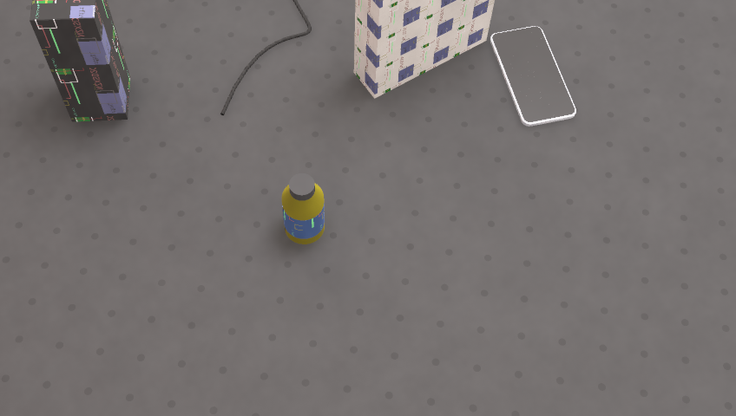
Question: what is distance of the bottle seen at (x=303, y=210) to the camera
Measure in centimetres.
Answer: Around 114.7 centimeters.

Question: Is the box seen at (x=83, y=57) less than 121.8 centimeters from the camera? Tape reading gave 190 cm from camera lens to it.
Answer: Nope.

